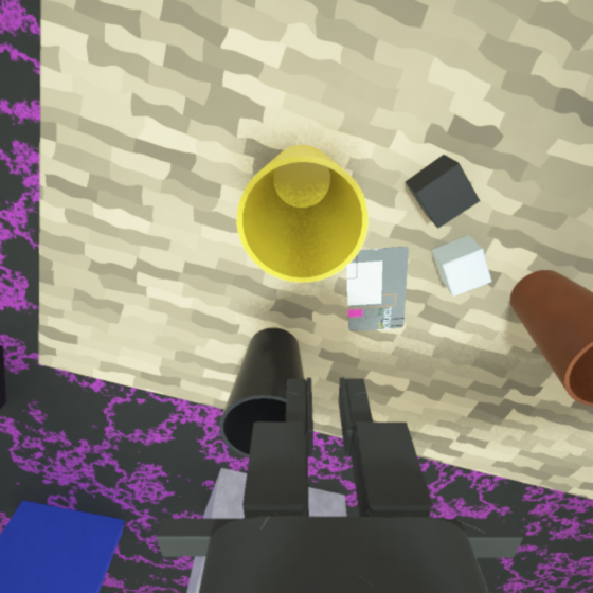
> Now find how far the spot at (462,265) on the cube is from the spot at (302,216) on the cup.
~134 millimetres
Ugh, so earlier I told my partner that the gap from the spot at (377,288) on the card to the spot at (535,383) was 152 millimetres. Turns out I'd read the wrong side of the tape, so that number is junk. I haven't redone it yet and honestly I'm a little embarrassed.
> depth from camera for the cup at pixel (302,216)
~304 millimetres
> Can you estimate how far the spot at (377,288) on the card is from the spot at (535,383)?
~215 millimetres
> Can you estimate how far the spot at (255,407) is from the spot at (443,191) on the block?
~242 millimetres
